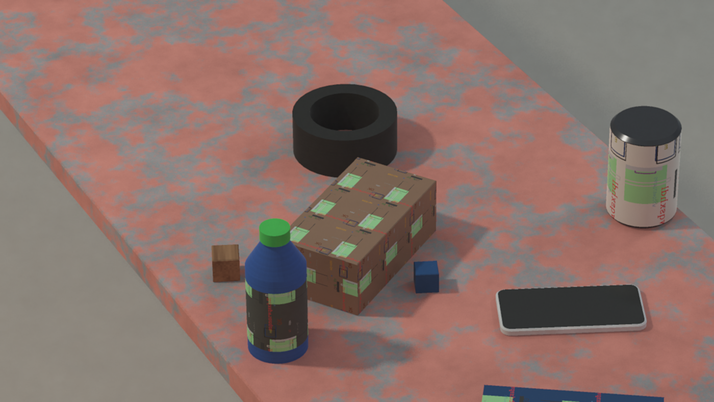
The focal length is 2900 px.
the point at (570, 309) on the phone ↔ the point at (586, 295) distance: 0.03 metres
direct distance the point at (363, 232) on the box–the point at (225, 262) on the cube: 0.15 metres
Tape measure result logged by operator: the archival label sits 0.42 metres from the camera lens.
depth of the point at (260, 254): 2.8 metres
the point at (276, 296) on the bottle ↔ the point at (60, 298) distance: 1.38 metres
